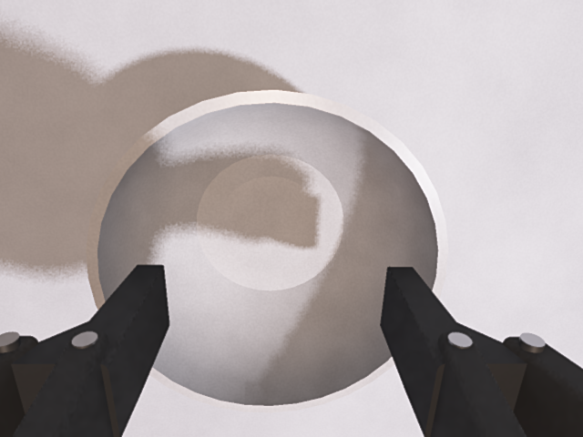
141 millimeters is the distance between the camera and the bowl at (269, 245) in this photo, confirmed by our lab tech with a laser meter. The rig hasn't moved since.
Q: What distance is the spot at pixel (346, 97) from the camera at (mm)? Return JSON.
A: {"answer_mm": 128}
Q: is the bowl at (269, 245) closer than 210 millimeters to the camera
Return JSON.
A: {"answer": true}
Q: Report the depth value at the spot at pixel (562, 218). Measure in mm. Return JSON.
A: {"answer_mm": 148}
